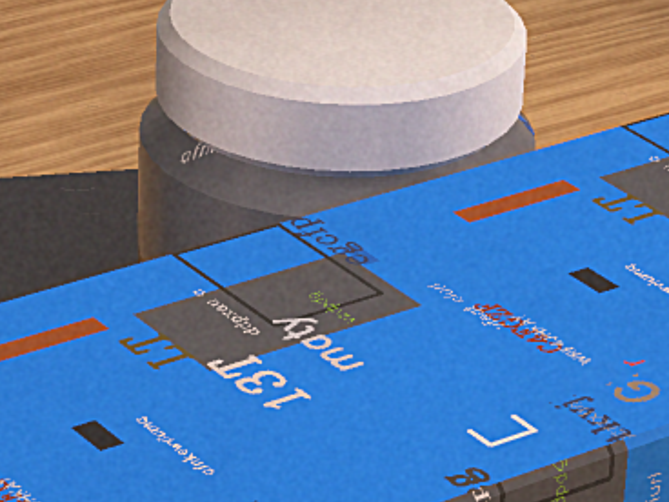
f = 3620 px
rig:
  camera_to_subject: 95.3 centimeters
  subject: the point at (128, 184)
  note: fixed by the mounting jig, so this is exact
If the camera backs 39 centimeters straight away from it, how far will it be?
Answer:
134.3 centimeters
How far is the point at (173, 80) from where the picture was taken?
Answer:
66.1 centimeters
